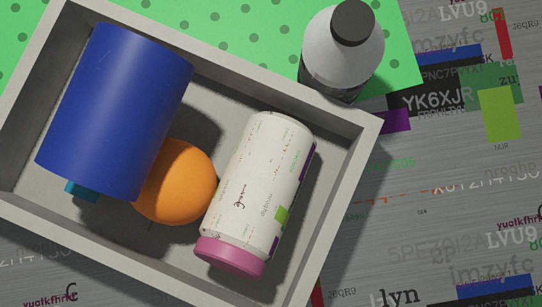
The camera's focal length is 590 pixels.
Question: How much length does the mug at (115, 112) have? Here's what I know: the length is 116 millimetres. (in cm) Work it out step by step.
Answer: Real size = 11.6 cm (your figure)
There's nothing to calculate: the length is 11.6 cm.
